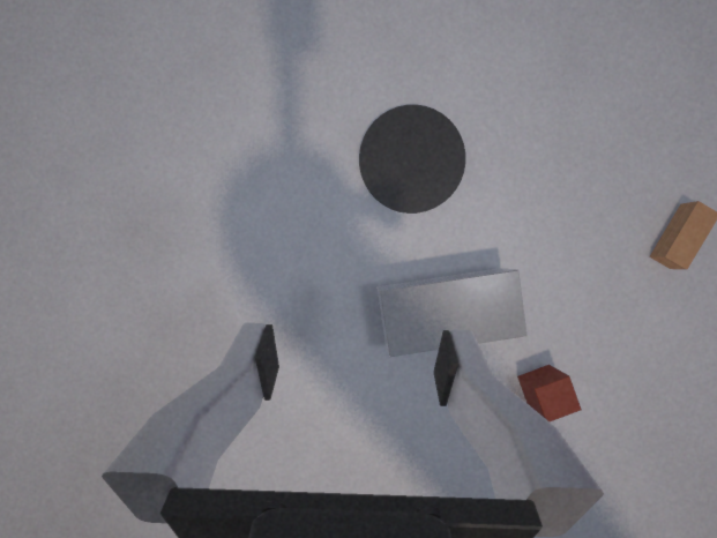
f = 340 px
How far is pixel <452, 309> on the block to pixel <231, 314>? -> 177mm
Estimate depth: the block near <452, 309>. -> 248mm
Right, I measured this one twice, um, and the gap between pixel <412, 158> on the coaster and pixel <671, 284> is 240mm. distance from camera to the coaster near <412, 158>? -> 273mm
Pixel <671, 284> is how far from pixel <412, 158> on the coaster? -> 240mm
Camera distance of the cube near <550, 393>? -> 256mm
